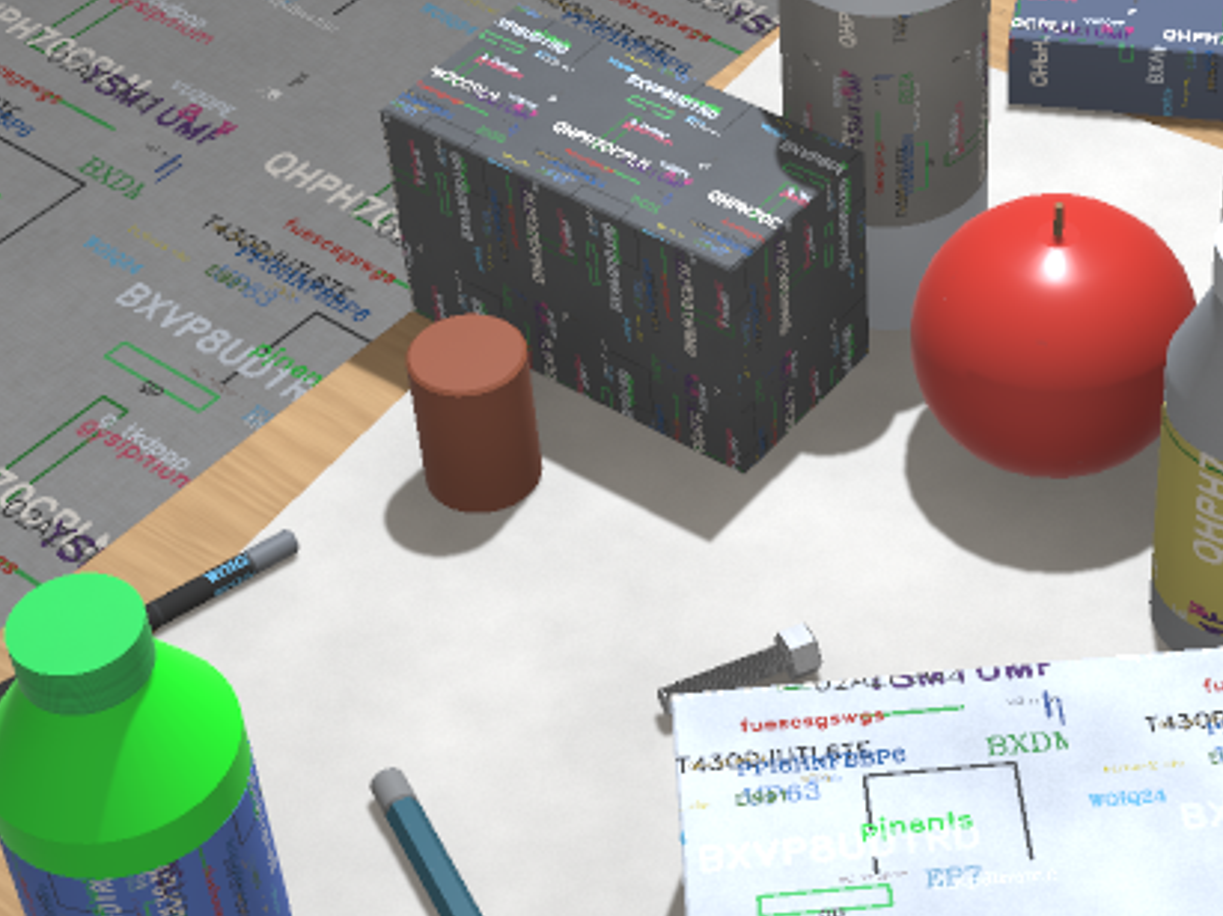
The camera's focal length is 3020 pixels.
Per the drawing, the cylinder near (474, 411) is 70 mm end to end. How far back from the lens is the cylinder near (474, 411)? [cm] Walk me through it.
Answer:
Actual size ≈ 7.0 cm (as stated)
Edge pixels: (459, 315), (491, 509)
Size in the image = sqrt((491 - 459)^2 + (509 - 315)^2) = 197 px
Distance = focal length * actual size / size in the image = 3020 * 7.0 / 197 = 107.3 cm
